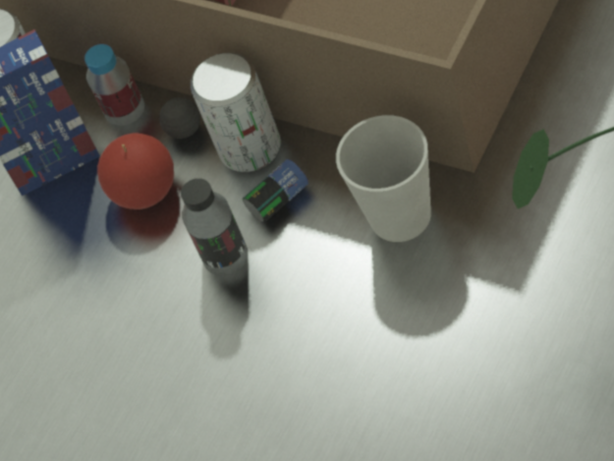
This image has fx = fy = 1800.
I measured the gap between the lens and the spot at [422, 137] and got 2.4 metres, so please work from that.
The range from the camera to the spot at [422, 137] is 2.4 metres.
